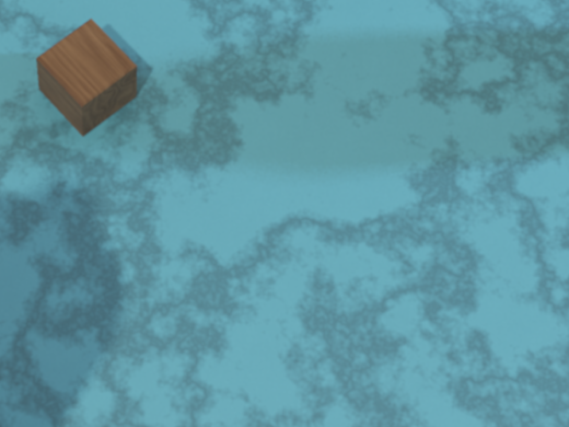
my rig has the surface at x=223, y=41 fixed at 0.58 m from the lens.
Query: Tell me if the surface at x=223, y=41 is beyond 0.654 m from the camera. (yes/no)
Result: no
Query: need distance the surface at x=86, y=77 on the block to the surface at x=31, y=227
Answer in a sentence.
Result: Measured point to point, the surface at x=86, y=77 on the block and the surface at x=31, y=227 are 0.052 m apart.
